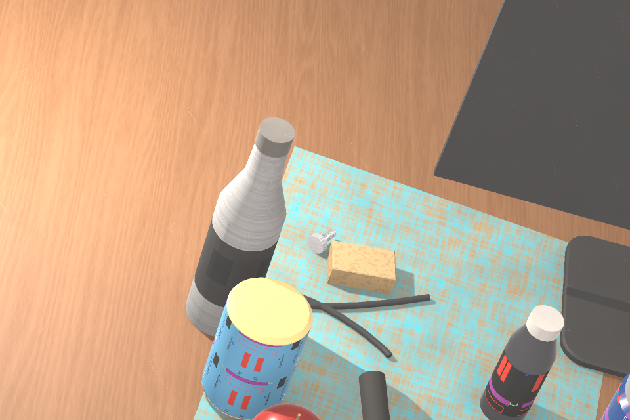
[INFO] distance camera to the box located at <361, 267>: 6.1 ft
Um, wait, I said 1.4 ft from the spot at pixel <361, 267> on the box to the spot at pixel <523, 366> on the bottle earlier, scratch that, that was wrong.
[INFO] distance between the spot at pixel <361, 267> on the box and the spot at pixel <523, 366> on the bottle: 0.7 ft
